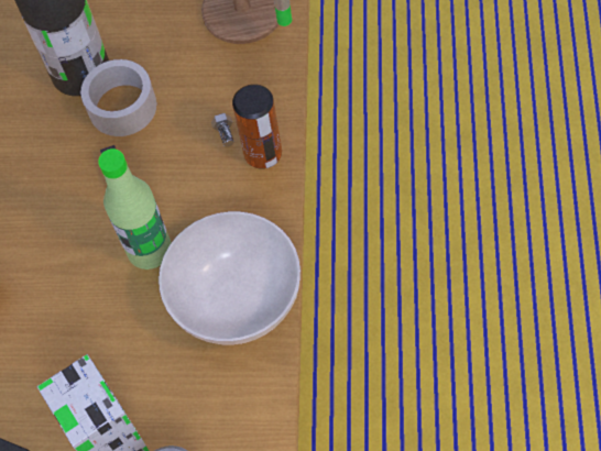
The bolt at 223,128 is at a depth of 1.57m.
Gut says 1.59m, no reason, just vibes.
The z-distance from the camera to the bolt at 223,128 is 1.57m.
